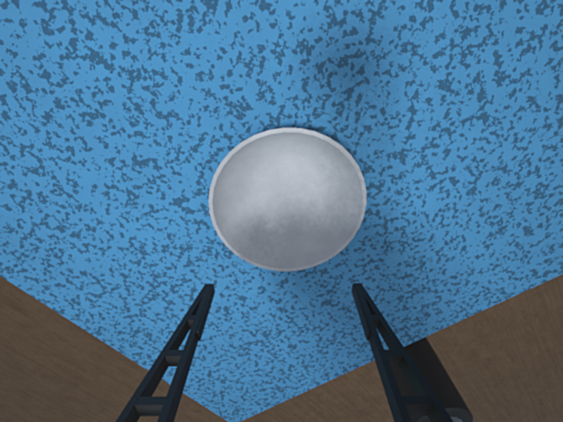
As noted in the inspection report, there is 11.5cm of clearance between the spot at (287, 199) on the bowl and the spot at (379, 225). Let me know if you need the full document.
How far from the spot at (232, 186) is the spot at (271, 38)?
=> 13.6cm
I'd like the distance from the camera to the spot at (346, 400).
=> 168.6cm
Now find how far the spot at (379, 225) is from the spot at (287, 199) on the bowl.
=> 11.5cm
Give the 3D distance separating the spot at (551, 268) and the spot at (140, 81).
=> 52.8cm
